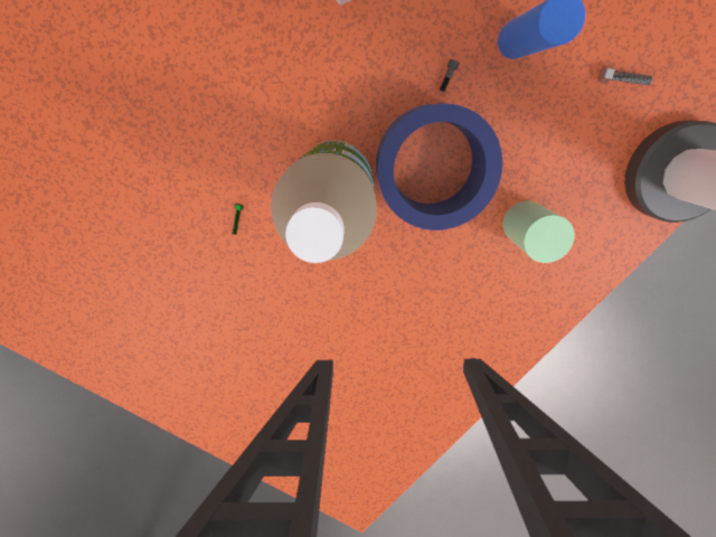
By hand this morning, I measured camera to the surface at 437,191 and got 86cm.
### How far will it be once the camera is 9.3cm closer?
76.7cm

